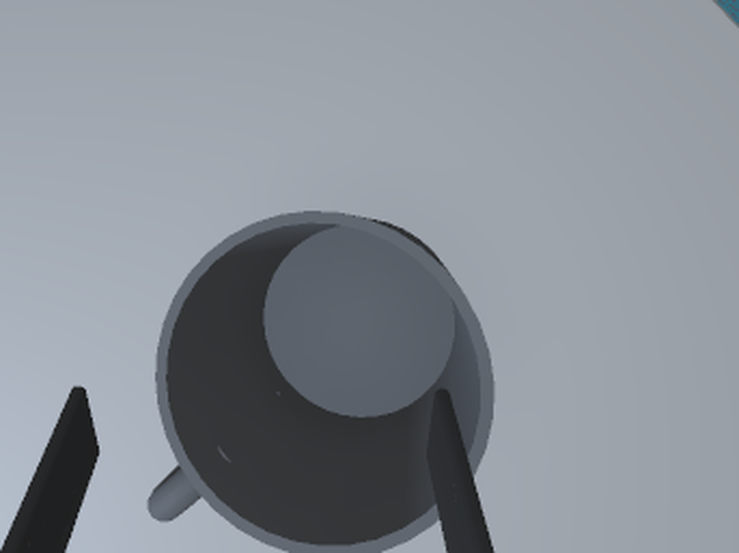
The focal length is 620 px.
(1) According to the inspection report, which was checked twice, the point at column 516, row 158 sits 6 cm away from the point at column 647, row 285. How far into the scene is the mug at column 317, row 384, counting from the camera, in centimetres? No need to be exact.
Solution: ~23 cm
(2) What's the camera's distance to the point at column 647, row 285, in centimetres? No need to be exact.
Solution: ~22 cm
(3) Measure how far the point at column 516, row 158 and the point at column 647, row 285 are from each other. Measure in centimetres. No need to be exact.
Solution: 6 cm
